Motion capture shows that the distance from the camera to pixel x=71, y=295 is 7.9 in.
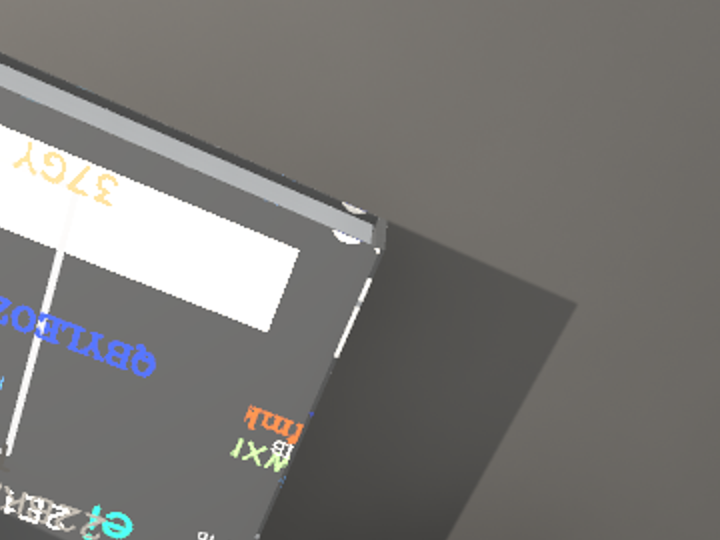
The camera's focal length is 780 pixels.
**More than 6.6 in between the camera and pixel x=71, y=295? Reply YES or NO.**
YES

